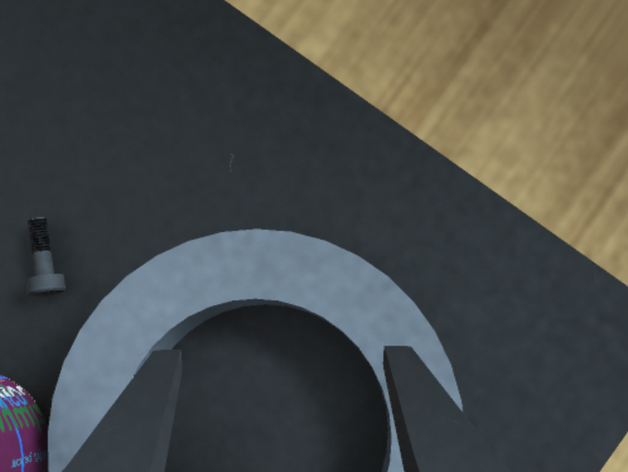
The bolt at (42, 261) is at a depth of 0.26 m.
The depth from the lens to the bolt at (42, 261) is 0.26 m.
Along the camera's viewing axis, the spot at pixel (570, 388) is 0.253 m out.
